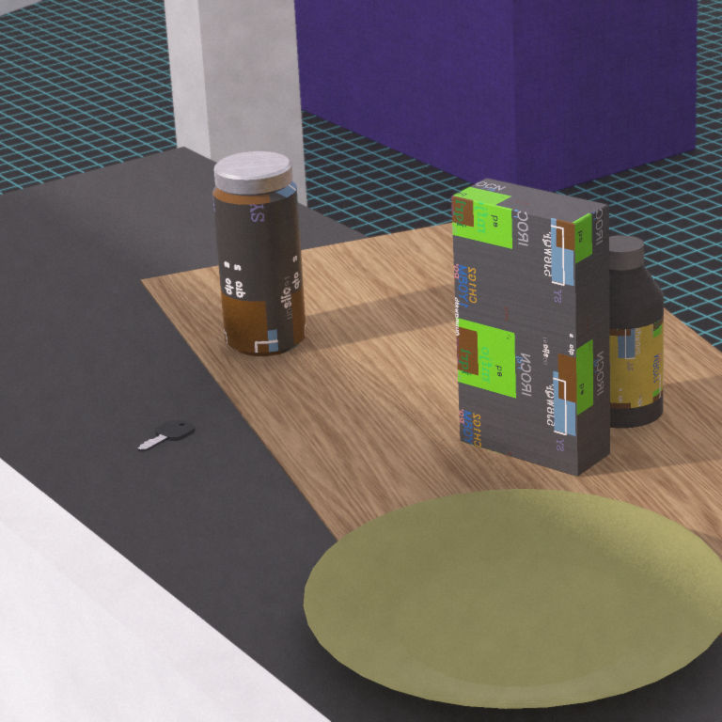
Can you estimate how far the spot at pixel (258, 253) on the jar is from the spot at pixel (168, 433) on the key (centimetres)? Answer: around 16 cm
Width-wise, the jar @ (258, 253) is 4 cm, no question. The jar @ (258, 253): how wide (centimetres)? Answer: 4 cm
